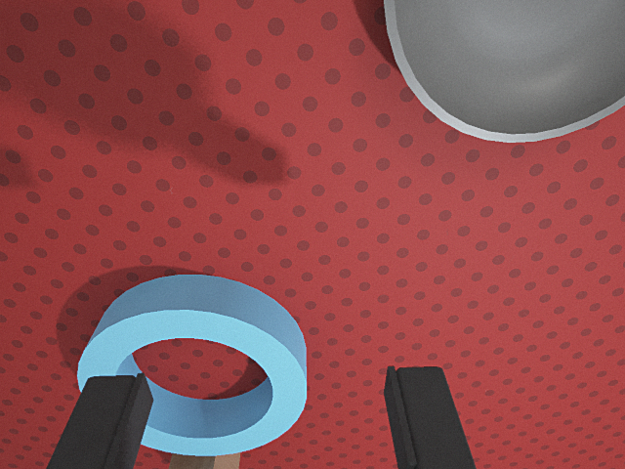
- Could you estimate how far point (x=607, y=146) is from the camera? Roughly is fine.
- 17 centimetres
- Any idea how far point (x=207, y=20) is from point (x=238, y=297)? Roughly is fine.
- 11 centimetres
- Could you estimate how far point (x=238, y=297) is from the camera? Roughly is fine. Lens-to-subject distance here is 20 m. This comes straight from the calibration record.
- About 20 centimetres, going by the photo. Is 20 m a typo?
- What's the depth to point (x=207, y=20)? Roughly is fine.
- 14 centimetres
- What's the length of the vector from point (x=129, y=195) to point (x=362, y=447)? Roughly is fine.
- 22 centimetres
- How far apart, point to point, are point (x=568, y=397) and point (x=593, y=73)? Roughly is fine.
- 20 centimetres
